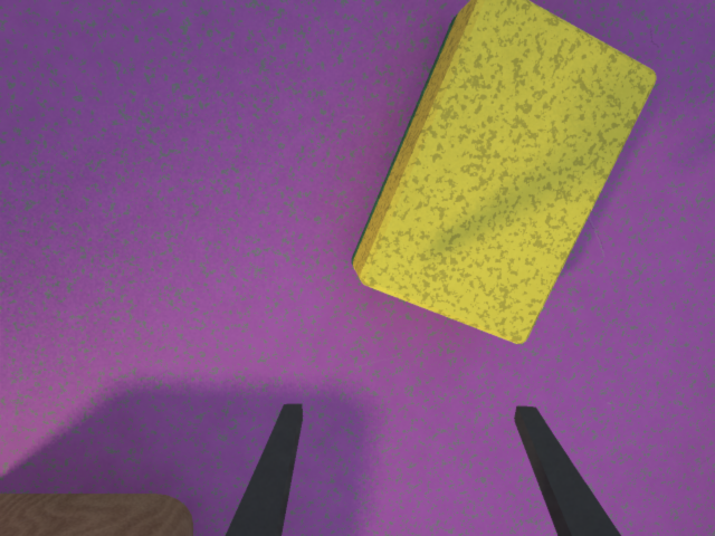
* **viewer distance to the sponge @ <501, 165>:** 6.2 inches.
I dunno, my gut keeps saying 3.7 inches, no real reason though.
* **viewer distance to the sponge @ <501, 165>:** 6.2 inches.
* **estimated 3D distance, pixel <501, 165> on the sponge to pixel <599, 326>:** 4.3 inches.
